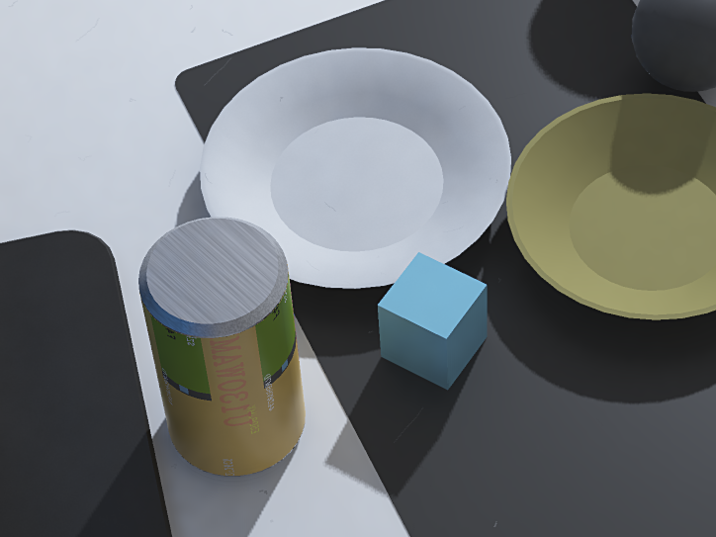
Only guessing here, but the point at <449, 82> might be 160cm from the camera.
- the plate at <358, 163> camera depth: 118cm
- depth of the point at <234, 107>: 119cm
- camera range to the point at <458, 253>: 112cm
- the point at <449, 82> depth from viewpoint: 119cm
